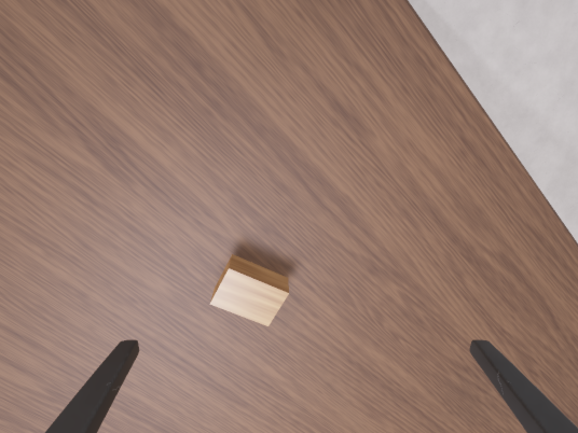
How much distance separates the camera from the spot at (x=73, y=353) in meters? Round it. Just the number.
0.26
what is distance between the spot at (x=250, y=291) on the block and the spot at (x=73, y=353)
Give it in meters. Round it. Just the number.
0.16
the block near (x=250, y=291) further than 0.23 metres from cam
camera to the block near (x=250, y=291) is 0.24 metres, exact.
Yes.
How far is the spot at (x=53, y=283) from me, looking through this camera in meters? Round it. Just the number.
0.25
